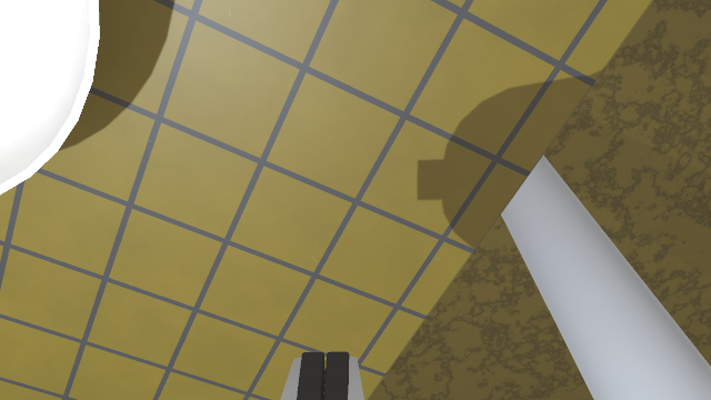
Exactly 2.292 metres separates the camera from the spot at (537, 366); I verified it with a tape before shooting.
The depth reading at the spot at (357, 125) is 0.348 metres.
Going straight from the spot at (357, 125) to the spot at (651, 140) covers 1.76 metres.
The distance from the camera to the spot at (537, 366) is 2.292 metres.
